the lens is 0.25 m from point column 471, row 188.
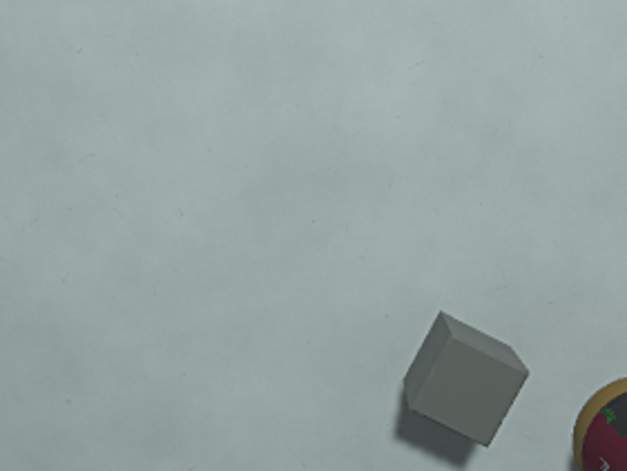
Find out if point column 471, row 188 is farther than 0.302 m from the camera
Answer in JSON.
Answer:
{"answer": false}
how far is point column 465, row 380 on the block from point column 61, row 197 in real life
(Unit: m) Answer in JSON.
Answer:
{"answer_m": 0.154}
